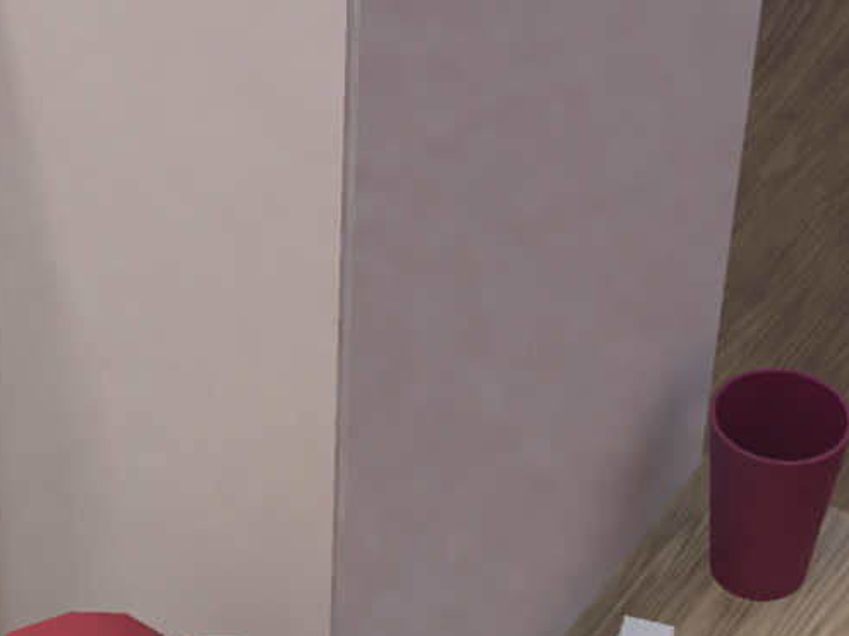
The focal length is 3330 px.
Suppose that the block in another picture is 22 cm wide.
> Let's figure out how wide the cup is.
~7 cm
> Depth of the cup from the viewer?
~176 cm
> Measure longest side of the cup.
~13 cm
